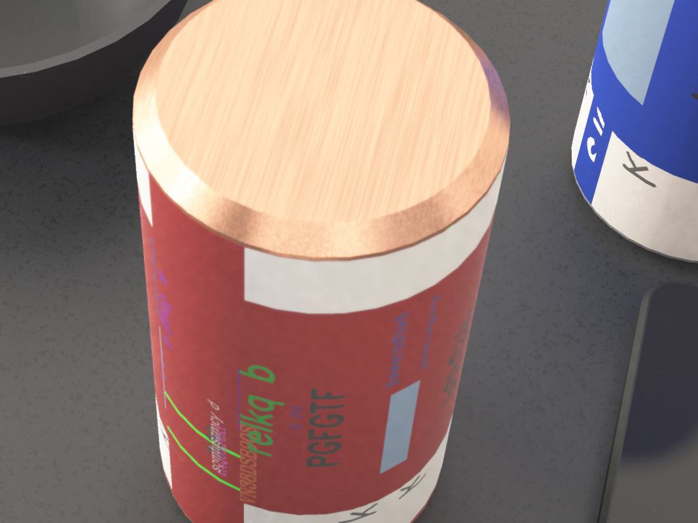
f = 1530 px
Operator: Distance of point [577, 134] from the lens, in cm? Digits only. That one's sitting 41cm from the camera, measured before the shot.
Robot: 41
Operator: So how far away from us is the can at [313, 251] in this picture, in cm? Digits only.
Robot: 24.9
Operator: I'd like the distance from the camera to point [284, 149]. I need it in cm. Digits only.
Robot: 25.8
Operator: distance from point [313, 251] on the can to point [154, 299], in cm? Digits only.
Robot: 5.5
